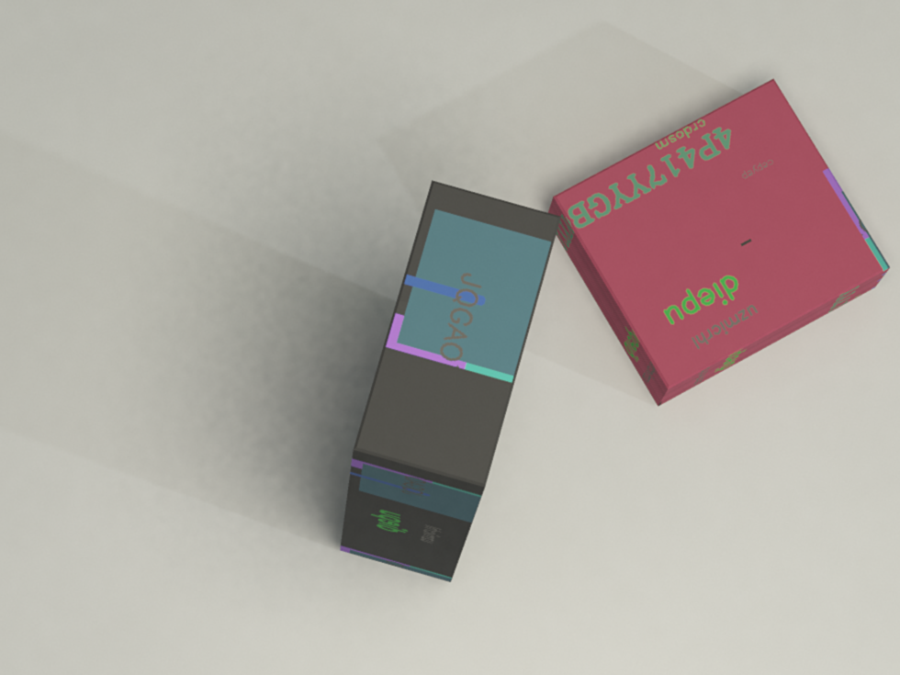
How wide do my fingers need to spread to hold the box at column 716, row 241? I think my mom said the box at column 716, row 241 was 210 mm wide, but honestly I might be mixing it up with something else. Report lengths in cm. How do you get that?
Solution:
Distance from the camera ≈ 105.0 cm
Edges: (598, 305), (834, 176)
Span in pixels = sqrt((834 - 598)^2 + (305 - 176)^2) = 269 px
Focal length ≈ 3060 px
Actual span = distance from the camera * span in pixels / focal length = 105.0 * 269 / 3060 = 9.2 cm
